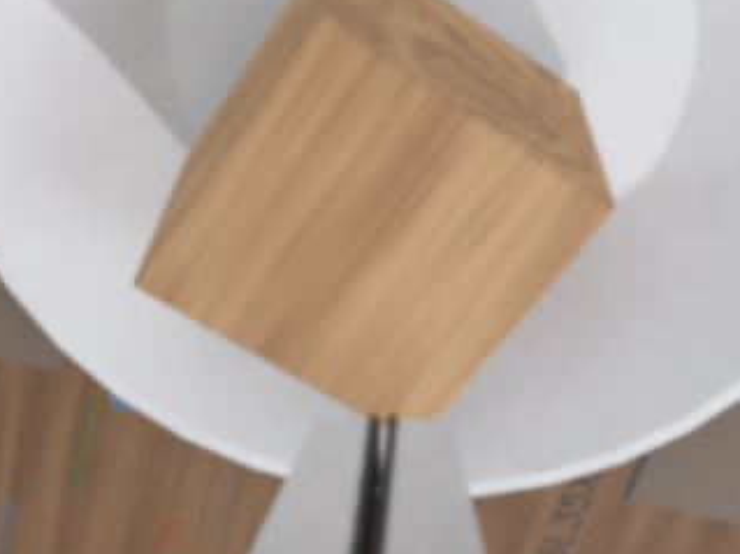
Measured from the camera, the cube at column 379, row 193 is 17.5 centimeters away.
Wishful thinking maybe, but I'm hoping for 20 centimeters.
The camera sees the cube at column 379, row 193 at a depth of 17.5 centimeters.
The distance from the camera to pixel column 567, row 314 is 23.6 centimeters.
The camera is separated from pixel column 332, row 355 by 18.8 centimeters.
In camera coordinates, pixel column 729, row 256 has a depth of 22.3 centimeters.
